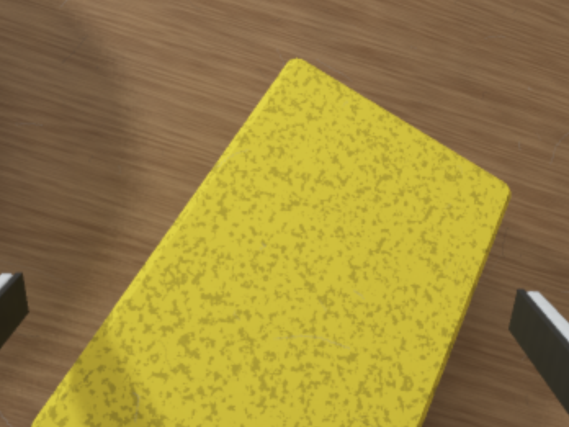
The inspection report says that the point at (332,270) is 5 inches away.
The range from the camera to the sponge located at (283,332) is 5 inches.
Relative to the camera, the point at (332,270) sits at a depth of 5 inches.
